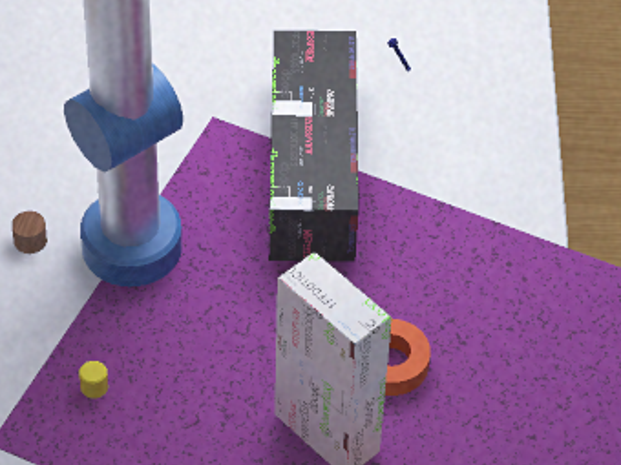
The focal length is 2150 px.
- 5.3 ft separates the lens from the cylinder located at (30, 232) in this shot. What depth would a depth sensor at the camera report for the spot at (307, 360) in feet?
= 4.8
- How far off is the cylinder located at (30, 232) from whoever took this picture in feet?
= 5.3
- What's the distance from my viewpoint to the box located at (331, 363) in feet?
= 4.7
